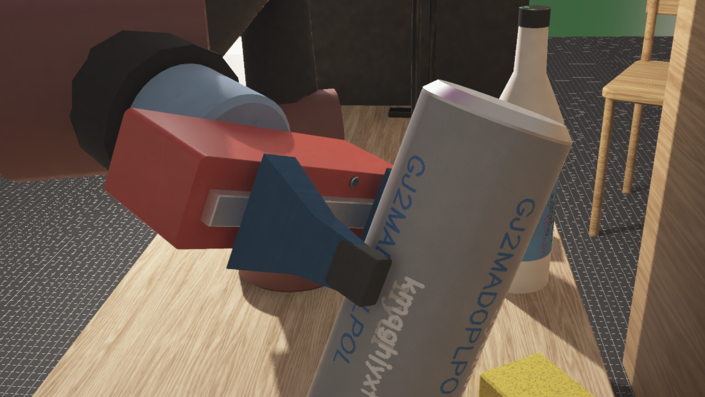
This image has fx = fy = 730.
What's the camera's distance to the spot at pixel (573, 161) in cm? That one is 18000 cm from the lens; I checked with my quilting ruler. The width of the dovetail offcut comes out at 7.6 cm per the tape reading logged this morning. It looks closer to 282.7 cm, so I'd double-check that 18000 cm.
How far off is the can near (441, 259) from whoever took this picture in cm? 23.2 cm
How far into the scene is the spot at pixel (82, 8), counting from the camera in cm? 35.8 cm
